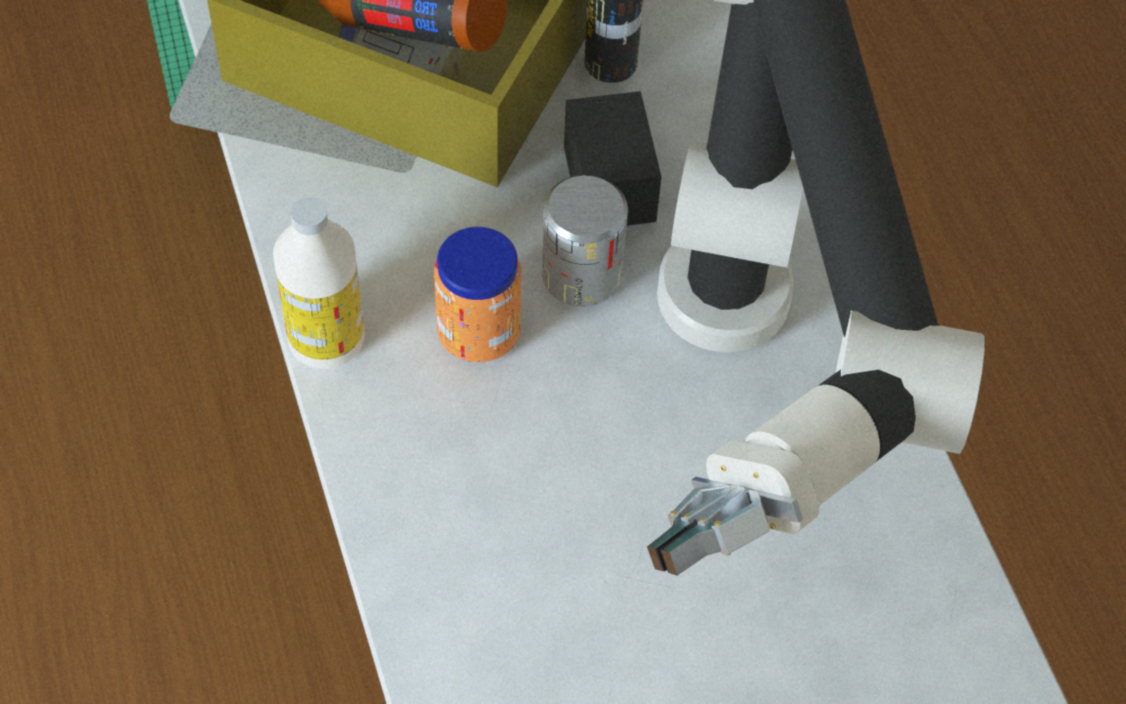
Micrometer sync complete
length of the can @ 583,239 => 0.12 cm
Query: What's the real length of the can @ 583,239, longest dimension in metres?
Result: It looks closer to 0.12 m, so I'd double-check that 0.12 cm.
